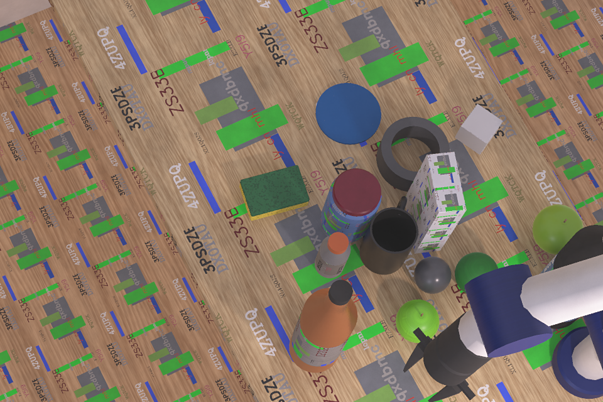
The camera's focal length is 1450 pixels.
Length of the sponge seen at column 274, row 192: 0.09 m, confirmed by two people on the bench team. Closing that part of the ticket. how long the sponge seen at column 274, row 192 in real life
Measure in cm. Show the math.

Actual size = 9.0 cm (from the question)
So the length is 9.0 cm.
